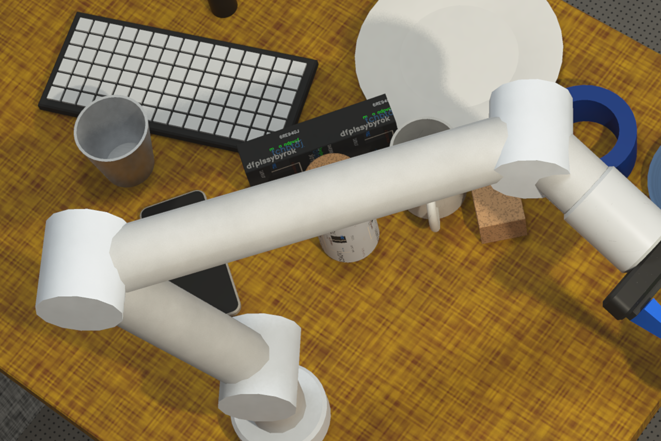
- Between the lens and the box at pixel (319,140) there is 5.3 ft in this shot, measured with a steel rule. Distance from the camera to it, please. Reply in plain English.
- The camera is 5.3 ft from the box at pixel (319,140).
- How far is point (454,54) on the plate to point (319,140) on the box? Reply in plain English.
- Straight line: 0.6 ft.
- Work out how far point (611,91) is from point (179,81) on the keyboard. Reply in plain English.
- Straight line: 1.2 ft.
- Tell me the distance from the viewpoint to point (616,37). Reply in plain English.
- Depth: 5.6 ft.
